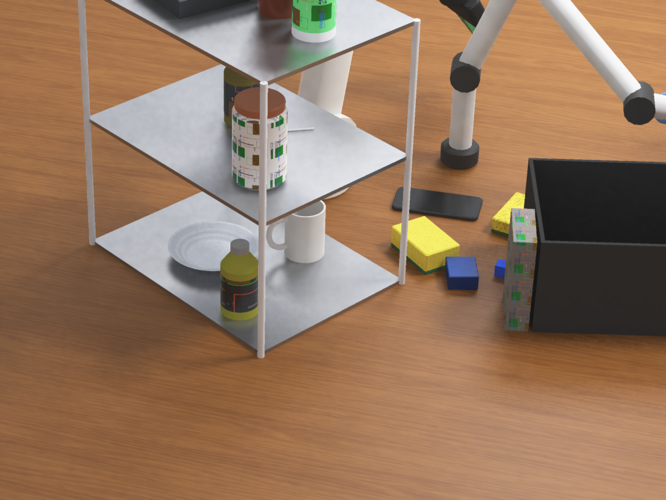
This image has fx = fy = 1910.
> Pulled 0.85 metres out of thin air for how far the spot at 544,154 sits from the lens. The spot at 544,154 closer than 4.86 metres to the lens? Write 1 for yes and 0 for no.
1
